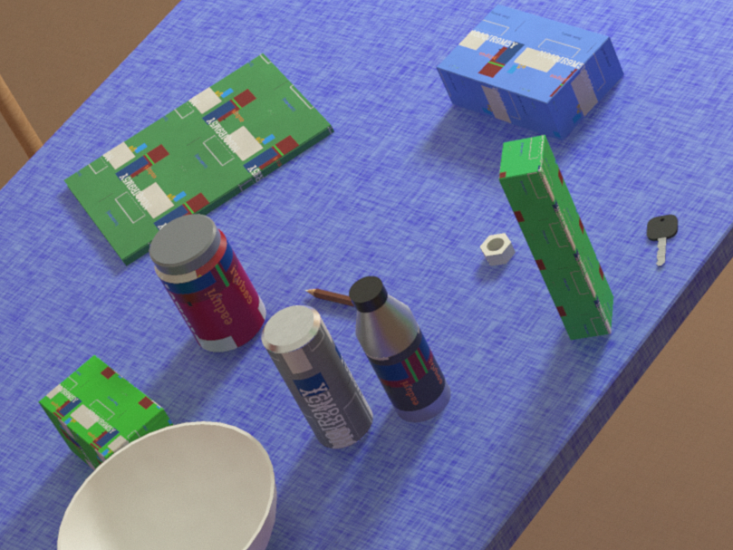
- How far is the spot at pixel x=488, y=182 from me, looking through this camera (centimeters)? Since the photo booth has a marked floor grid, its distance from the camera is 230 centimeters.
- 230 centimeters.
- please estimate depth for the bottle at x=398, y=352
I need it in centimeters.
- That's 206 centimeters.
